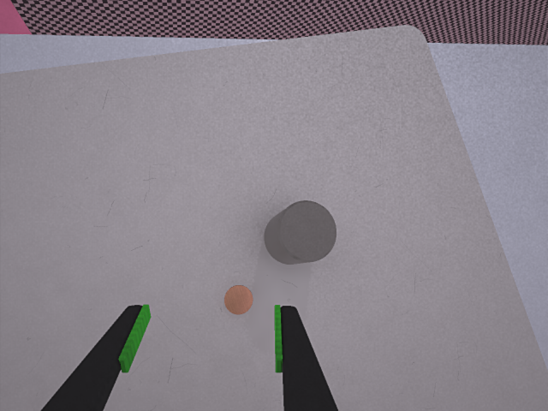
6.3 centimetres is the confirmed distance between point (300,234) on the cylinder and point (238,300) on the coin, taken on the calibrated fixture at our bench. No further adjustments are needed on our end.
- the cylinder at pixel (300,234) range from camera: 21.1 centimetres
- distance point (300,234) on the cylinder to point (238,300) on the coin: 6.3 centimetres
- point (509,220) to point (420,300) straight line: 10.8 centimetres
